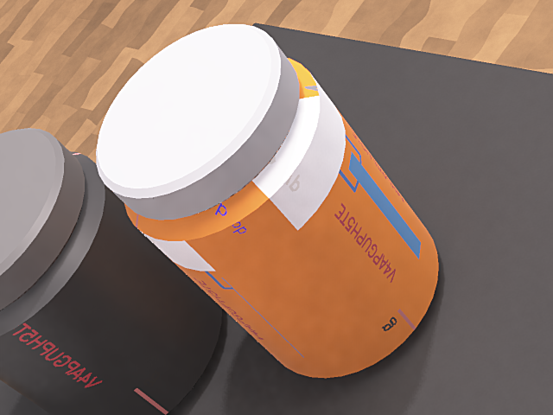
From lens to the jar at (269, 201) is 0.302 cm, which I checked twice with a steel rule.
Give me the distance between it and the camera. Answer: I think there's been a mix-up: it looks like 0.302 m, not 0.302 cm.
